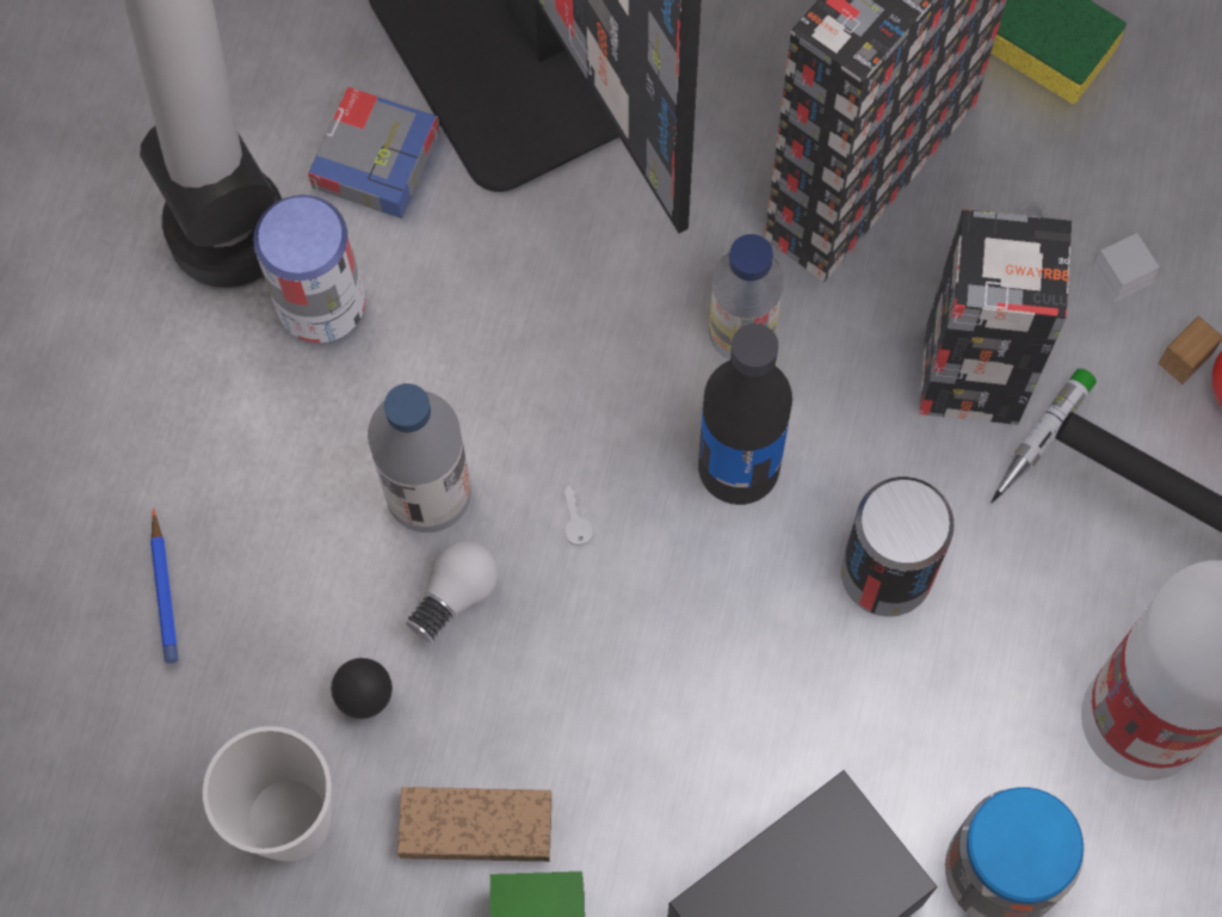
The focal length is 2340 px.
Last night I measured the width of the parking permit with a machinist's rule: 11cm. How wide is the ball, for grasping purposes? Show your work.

Depth ≈ 161.3 cm
Edges: (331, 688), (392, 688)
Apparent size = 392 − 331 = 61 px
Physical size = depth × apparent size ÷ focal length = 161.3 × 61 ÷ 2340 = 4.2 cm
